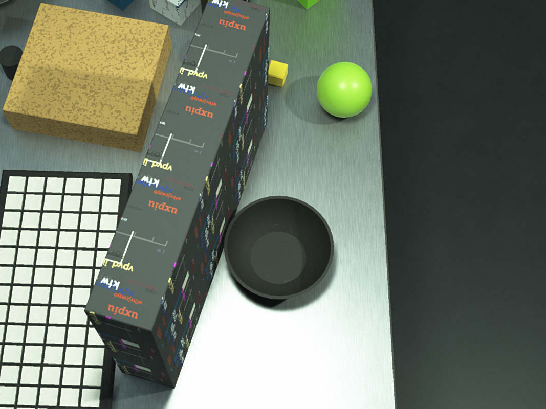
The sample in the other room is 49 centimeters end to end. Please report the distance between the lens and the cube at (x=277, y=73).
95.1 centimeters
